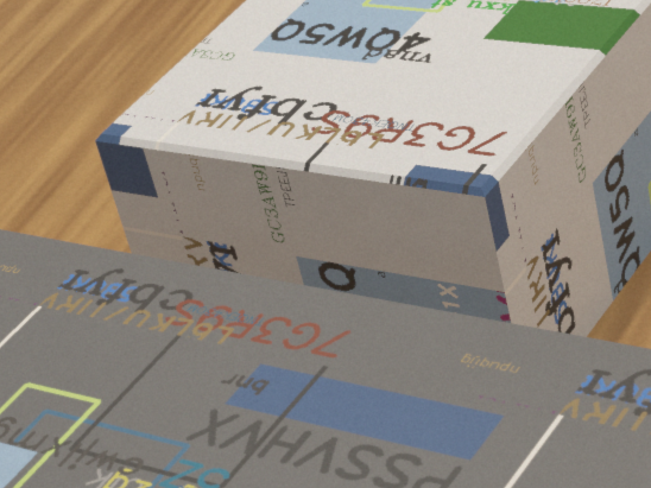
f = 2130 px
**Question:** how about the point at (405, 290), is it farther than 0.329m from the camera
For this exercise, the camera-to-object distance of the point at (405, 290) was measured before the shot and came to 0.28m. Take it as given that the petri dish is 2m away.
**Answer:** No.

